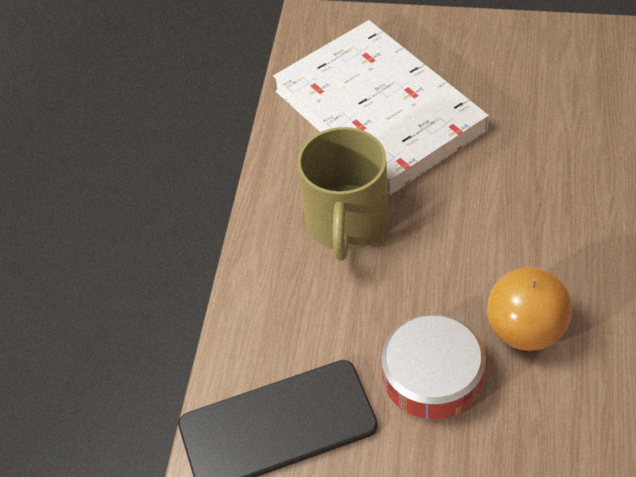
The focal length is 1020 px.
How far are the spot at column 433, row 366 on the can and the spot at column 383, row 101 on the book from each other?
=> Around 31.5 cm
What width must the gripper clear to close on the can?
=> Around 8.3 cm
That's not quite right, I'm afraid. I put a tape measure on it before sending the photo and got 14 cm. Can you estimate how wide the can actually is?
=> 14 cm
